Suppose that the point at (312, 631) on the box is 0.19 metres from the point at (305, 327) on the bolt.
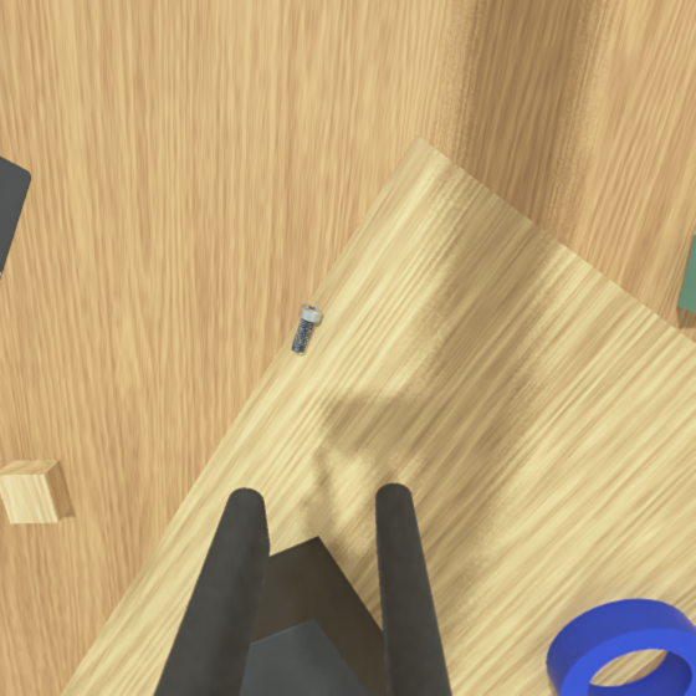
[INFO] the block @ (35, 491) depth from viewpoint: 0.298 metres
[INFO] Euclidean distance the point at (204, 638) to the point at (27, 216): 0.268 metres
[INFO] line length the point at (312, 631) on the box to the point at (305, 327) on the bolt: 0.19 metres
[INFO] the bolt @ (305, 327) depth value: 0.269 metres
